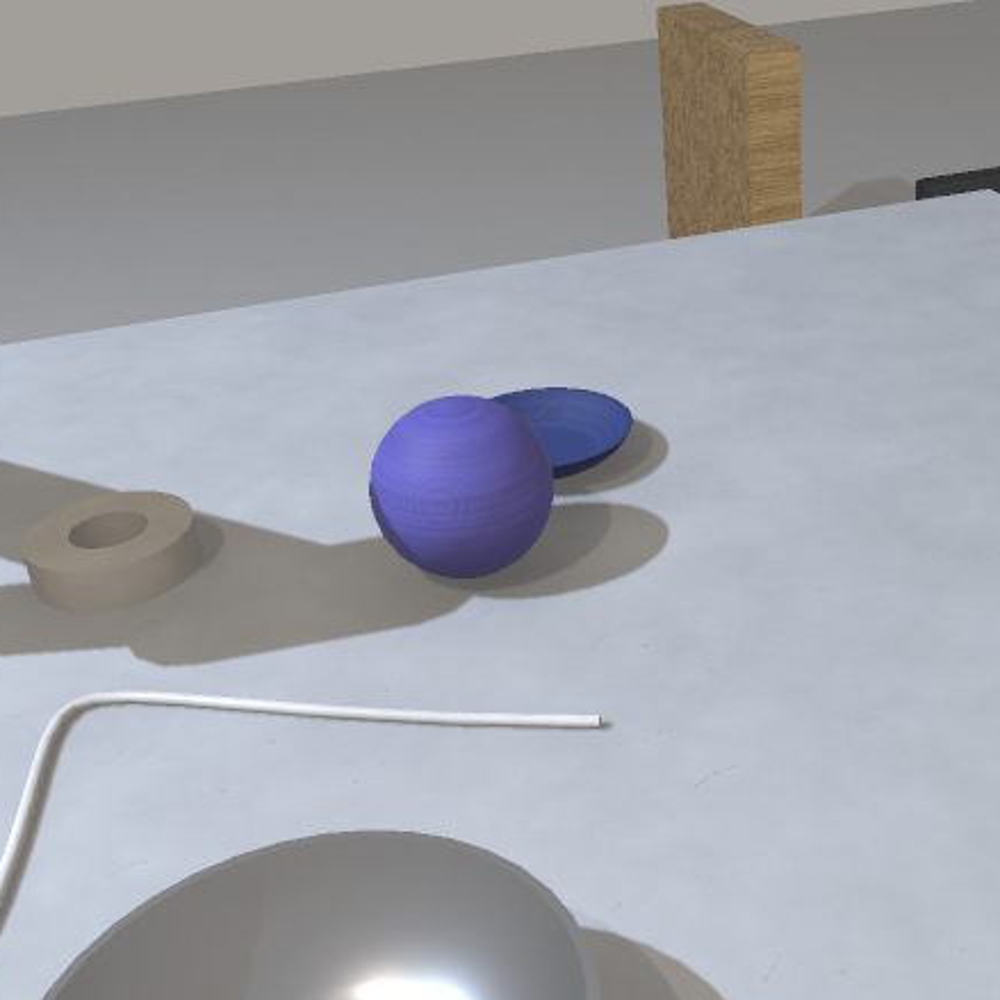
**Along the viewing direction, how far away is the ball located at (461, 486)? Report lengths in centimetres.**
~54.5 cm

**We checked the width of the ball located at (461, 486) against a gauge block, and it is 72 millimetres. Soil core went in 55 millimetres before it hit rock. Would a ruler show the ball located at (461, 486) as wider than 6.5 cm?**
Yes

